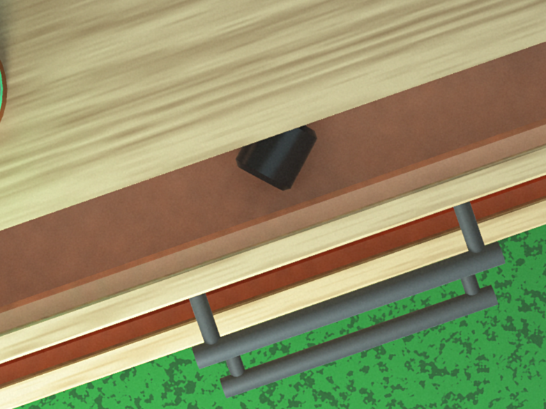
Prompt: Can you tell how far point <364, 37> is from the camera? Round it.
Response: roughly 83 cm

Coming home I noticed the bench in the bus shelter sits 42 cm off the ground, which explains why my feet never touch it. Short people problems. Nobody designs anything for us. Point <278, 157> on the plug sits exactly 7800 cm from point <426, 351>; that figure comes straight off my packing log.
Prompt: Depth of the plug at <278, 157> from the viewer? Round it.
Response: roughly 91 cm

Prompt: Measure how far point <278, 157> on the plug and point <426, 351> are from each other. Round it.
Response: About 31 cm, going by the photo. Is 7800 cm a typo?

